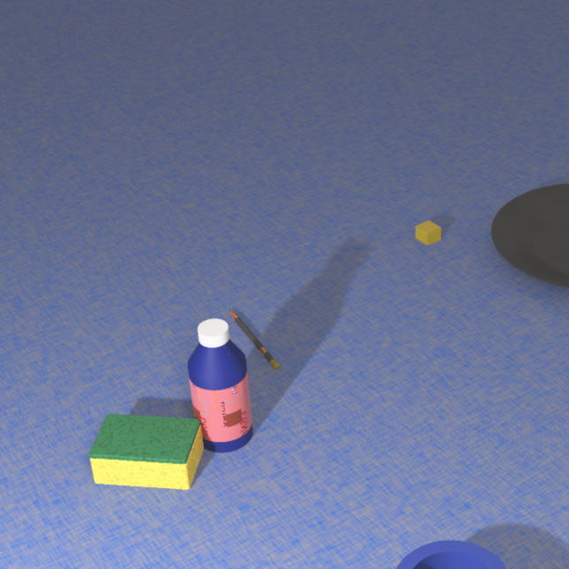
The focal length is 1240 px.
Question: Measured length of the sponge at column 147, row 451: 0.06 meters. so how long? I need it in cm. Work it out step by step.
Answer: Physical size = 6.0 cm (from the question)
There's nothing to calculate: the length is 6.0 cm.
